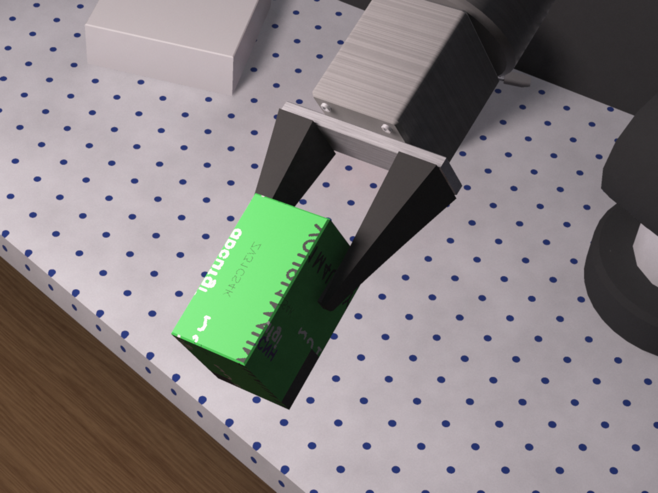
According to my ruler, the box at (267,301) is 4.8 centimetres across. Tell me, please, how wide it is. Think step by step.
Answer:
Physical size: about 4.8 cm (as stated)
There's nothing to calculate: the width is 4.8 cm.
